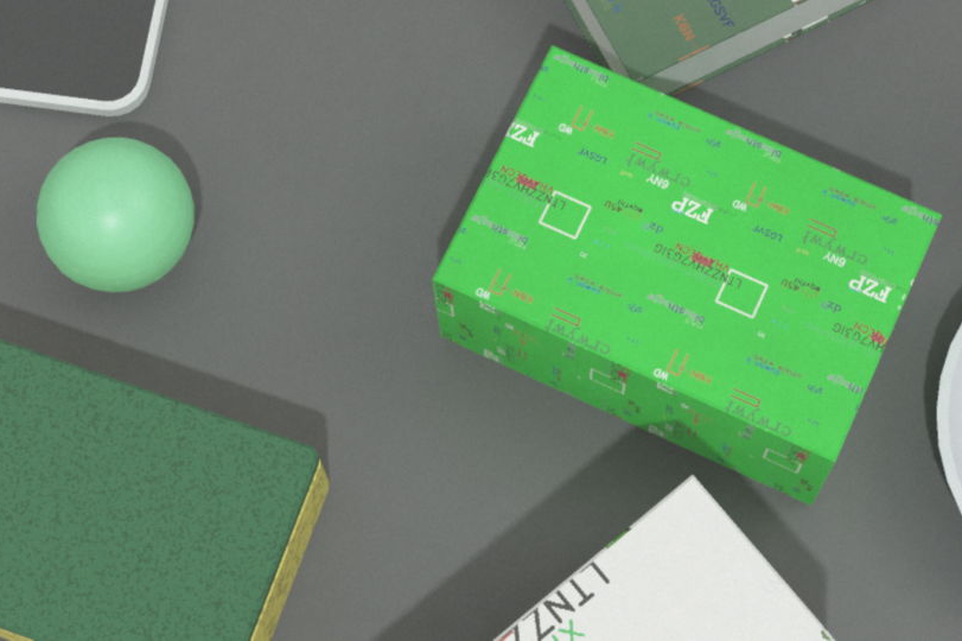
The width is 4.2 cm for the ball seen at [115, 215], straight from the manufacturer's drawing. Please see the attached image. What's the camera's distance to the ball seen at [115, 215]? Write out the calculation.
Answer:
Physical size = 4.2 cm, as given
Opposite edges: (37, 214), (193, 214)
Apparent size = 193 − 37 = 156 px
Focal length ≈ 2260 px
Depth = focal length × physical size / apparent size = 2260 × 4.2 / 156 = 60.8 cm
